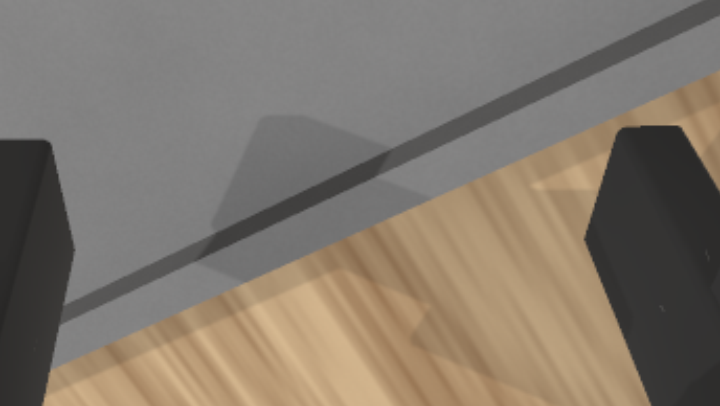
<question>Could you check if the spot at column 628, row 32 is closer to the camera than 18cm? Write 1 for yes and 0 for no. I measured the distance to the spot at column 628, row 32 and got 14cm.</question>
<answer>1</answer>
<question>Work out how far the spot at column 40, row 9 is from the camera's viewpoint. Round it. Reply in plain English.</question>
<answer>15cm from the camera.</answer>
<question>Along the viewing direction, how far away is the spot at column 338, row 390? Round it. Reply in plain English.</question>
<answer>It's 18cm away.</answer>
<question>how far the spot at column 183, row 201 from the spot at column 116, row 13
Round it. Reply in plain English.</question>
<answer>Straight line: 4cm.</answer>
